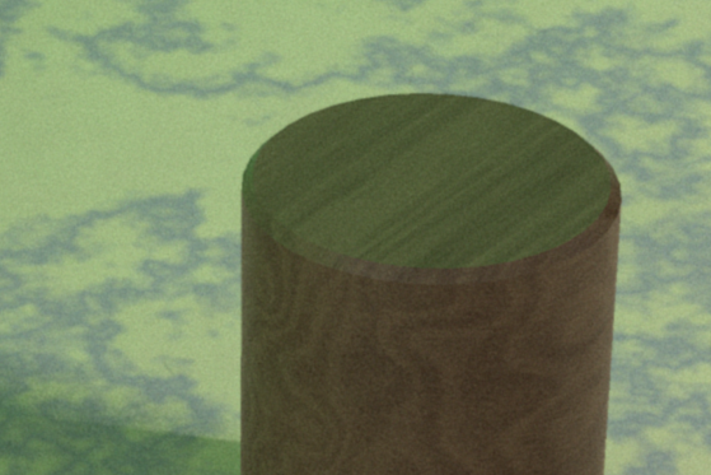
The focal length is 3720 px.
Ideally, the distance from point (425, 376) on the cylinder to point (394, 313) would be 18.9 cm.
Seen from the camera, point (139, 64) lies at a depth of 62.3 cm.
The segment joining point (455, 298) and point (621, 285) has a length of 11.7 cm.
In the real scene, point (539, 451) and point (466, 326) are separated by 2.3 cm, point to point.
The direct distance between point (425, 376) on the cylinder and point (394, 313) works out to 0.9 cm.
